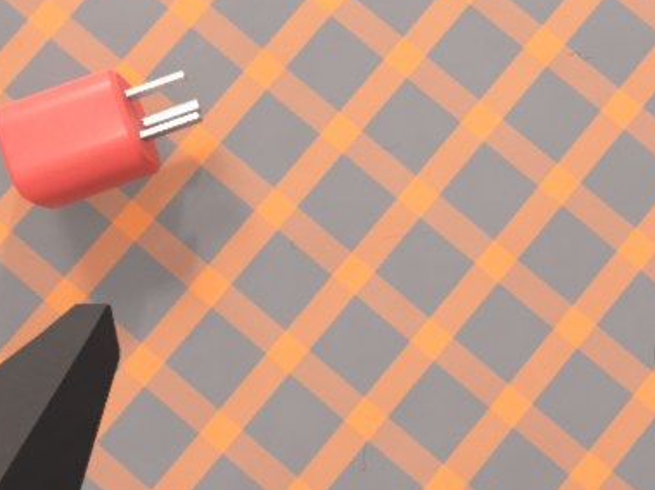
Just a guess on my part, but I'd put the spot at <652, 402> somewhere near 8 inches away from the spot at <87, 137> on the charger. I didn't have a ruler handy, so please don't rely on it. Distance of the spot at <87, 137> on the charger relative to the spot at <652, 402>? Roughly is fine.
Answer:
Estimated: 7 inches.
